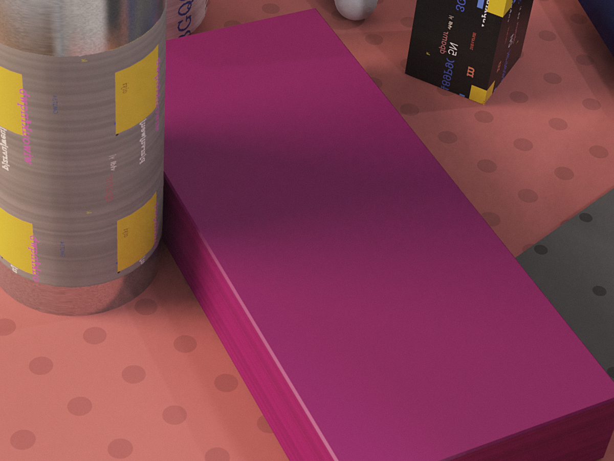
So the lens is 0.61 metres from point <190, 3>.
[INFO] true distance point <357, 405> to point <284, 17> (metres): 0.205
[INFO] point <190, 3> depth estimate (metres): 0.61
